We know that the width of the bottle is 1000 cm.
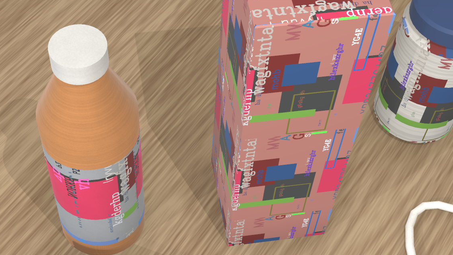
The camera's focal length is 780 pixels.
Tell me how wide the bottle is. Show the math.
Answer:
1000 cm can't be right, so I'll go by the picture.
Depth ≈ 44.0 cm
Edge pixels: (43, 151), (139, 128)
Span in the image = √((139 - 43)² + (151 - 128)²) = 99 px
True span = depth · span in the image / focal length = 44.0 · 99 / 780 = 5.6 cm
